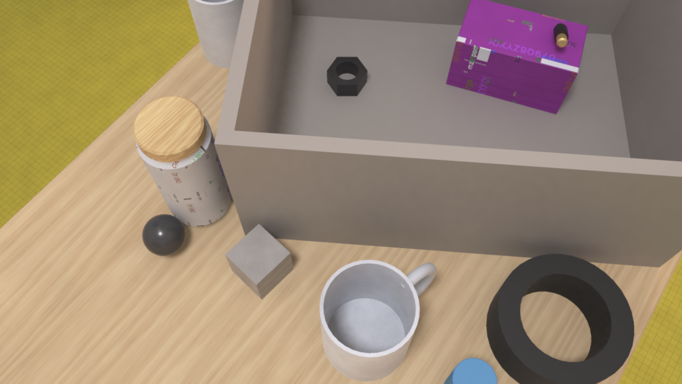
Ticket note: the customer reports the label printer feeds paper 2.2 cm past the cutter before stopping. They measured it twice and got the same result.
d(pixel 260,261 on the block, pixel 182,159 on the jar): 11.5 cm
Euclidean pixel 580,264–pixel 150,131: 38.4 cm
